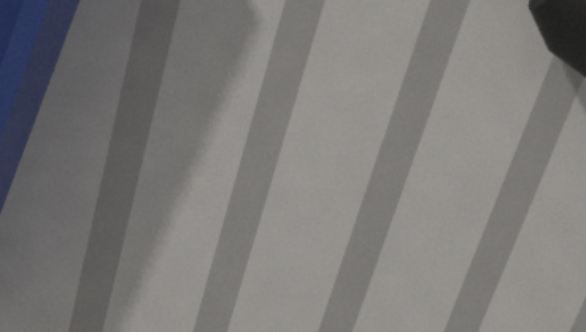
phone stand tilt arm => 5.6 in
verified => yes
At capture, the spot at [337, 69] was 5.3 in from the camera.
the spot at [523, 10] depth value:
5.1 in
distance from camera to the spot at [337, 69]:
5.3 in
